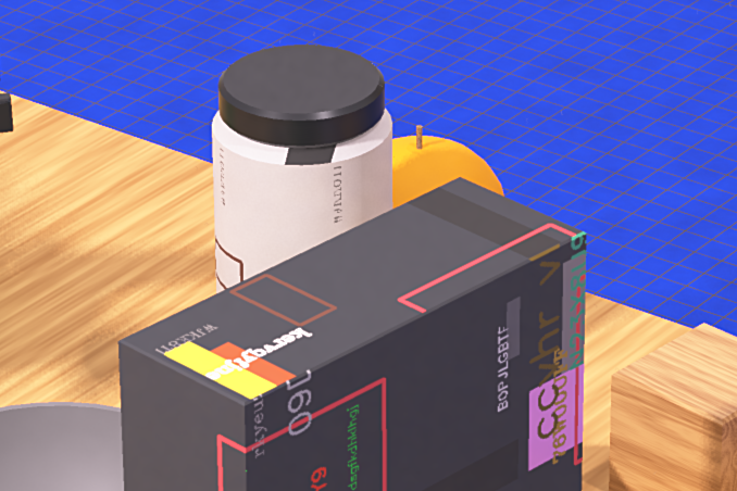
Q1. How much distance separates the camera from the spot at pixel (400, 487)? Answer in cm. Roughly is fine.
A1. Estimated at 145 centimeters.

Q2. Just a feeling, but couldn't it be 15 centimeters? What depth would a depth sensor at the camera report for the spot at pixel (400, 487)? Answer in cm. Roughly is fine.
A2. It's roughly 145 centimeters from the lens.

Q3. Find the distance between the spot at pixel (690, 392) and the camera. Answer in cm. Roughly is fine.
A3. Its depth is about 166 centimeters.

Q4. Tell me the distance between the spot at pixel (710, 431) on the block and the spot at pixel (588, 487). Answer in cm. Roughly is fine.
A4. Approximately 8 centimeters.

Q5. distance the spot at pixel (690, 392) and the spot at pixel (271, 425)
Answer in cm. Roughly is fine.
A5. About 31 centimeters, straight-line.

